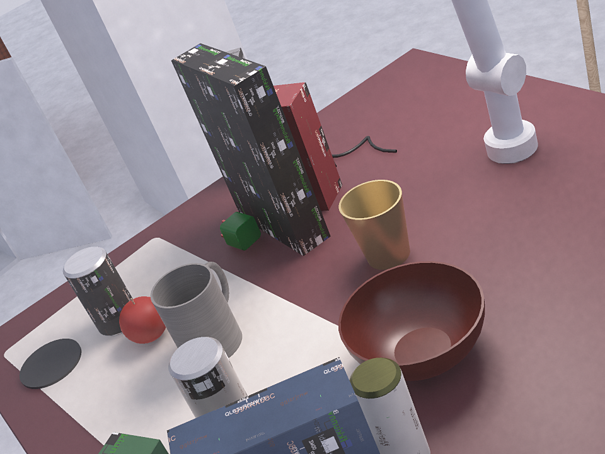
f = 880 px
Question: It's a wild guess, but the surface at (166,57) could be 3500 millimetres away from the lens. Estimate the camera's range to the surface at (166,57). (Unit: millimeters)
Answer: 2299 millimetres

